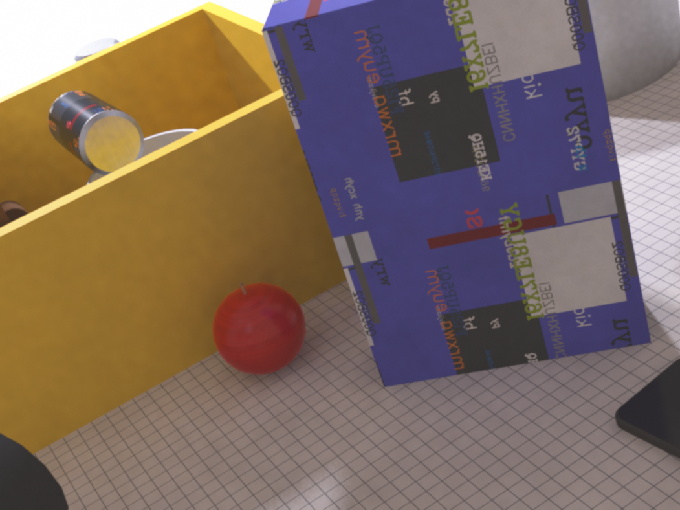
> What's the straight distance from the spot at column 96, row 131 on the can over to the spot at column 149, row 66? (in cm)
That's roughly 21.9 centimeters.
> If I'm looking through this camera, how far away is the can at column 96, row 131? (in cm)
That's 87.7 centimeters.
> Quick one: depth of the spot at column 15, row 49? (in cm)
179.4 centimeters, roughly.
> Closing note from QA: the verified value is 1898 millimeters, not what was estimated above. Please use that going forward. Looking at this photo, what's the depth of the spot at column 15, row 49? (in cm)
Depth: 189.8 centimeters.
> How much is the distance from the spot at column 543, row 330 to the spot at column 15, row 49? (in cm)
137 centimeters
